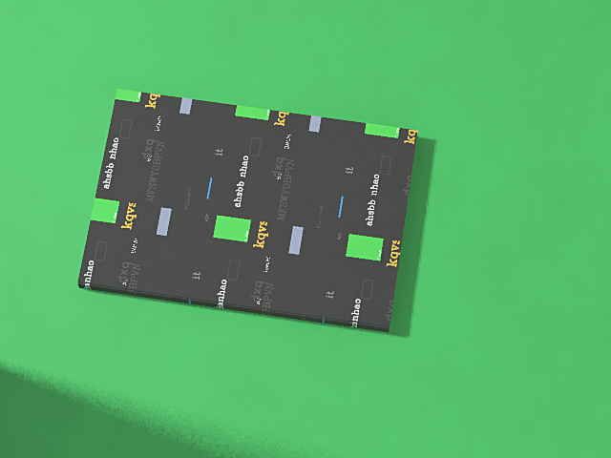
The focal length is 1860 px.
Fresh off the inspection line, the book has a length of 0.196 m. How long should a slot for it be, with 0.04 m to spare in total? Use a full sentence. That comes to 0.236 m.
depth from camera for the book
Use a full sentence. The depth of the book is 1.179 m.
